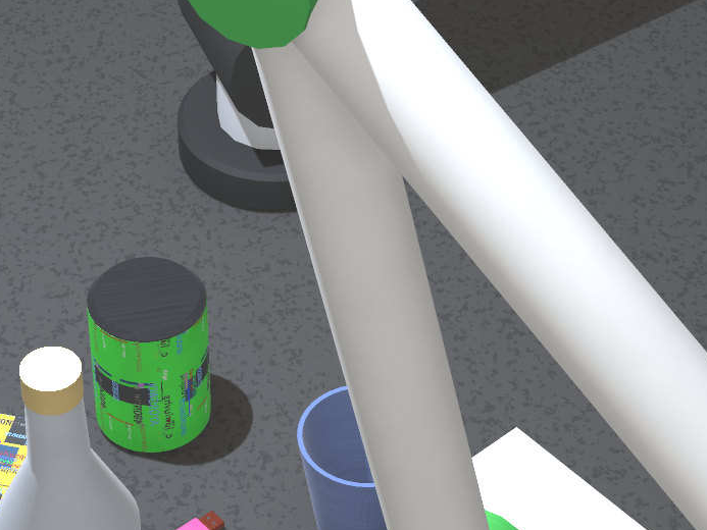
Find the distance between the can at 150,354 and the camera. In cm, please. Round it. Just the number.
140

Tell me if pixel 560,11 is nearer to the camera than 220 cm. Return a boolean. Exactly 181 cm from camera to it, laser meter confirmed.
True

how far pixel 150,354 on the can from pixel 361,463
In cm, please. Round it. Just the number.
15

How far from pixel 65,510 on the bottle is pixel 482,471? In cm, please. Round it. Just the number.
31

